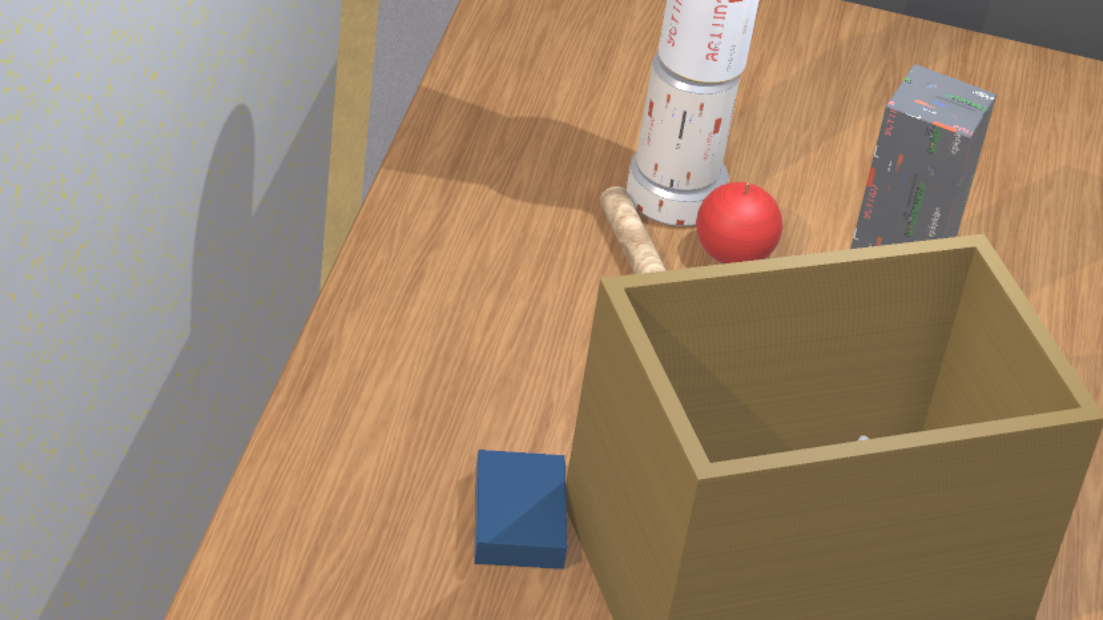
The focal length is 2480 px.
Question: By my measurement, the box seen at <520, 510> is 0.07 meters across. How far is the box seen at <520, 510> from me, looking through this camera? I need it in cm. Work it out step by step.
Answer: Physical size ≈ 7.0 cm (from the question)
Edges: (475, 508), (565, 510)
Size in the image = √((565 − 475)² + (510 − 508)²) = 90 px
Distance from the camera = focal length × physical size / size in the image = 2480 × 7.0 / 90 = 192.9 cm
